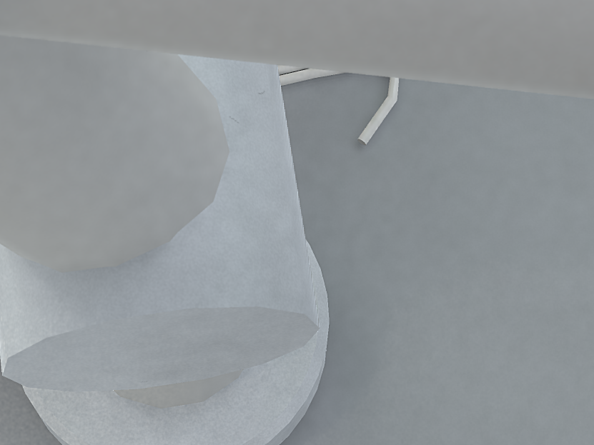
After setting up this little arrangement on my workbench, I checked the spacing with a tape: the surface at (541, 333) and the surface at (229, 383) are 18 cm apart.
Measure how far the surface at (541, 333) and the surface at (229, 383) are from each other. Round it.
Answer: 18 cm
